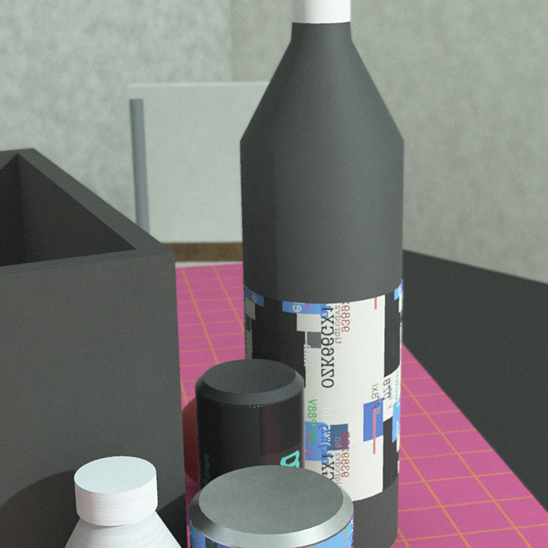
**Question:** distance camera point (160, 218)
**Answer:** roughly 94.8 inches

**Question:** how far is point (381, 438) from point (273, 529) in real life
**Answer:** roughly 7.9 inches

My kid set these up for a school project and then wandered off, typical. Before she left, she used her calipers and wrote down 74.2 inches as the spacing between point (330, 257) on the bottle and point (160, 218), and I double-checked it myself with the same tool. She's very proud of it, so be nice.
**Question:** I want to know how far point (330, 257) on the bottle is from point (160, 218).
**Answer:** 74.2 inches

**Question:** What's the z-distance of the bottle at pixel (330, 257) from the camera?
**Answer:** roughly 22.9 inches

